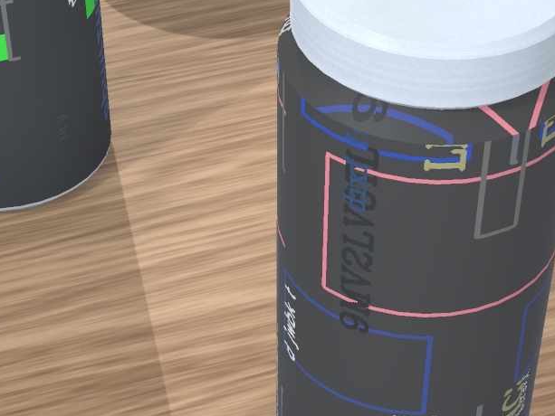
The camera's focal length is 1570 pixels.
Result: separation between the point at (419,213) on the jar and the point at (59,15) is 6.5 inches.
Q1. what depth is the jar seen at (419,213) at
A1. about 12.1 inches

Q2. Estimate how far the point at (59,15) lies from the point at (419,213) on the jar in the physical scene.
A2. 6.5 inches

